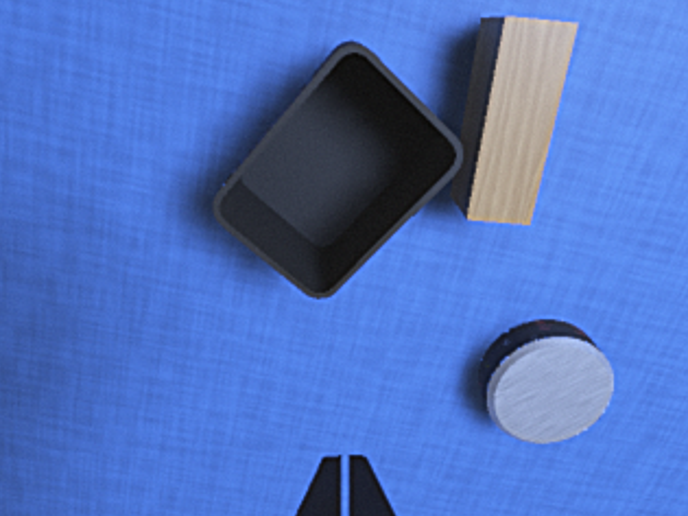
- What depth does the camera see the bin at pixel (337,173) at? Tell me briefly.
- About 367 millimeters.
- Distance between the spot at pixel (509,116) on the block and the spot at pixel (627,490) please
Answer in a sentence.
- I'd say 334 millimeters.
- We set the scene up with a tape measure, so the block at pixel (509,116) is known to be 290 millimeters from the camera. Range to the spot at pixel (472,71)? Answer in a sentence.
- It's 327 millimeters away.
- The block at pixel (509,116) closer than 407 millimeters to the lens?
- Yes
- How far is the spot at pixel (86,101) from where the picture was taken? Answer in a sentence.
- That's 332 millimeters.
